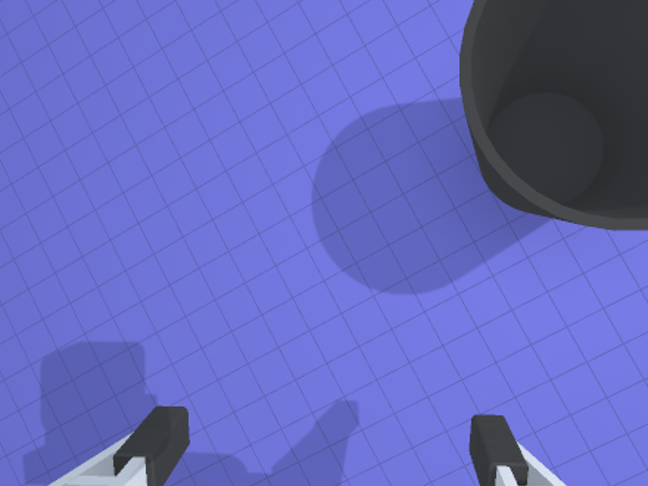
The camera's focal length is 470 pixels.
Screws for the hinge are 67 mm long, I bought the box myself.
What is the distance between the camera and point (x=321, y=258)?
236 mm.
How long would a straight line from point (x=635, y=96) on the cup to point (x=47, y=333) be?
303 mm.
